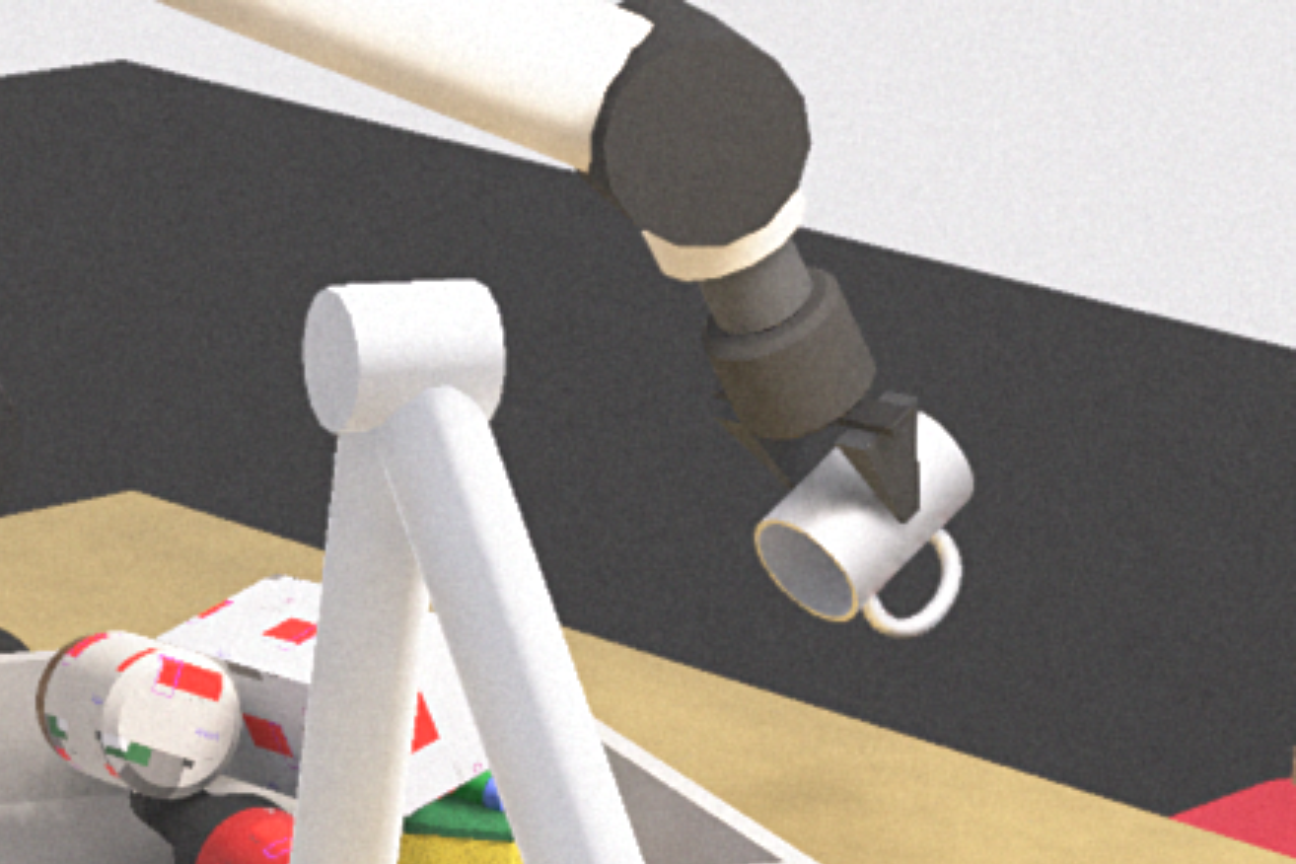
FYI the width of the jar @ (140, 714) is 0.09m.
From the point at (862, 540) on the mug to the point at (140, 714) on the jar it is 0.68m.
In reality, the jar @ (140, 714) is 0.09m wide.
